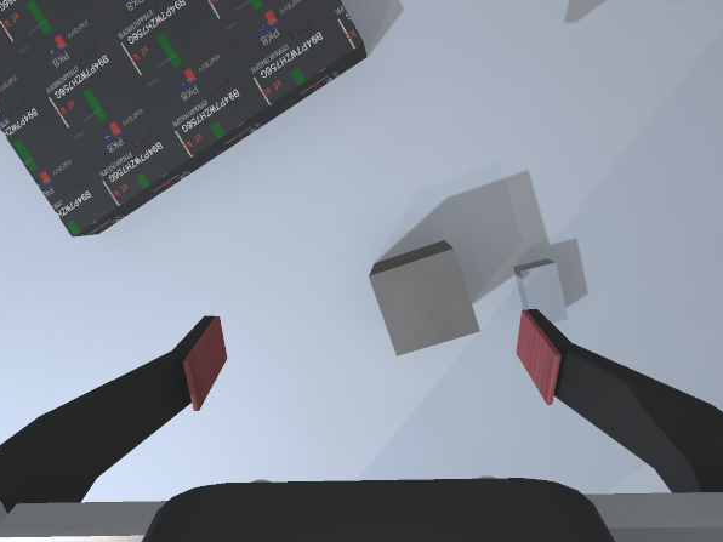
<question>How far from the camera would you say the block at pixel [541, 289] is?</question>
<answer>Depth: 25.5 cm.</answer>
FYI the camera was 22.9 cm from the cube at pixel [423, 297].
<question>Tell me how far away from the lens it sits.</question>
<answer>From what you told me, 22.9 cm.</answer>
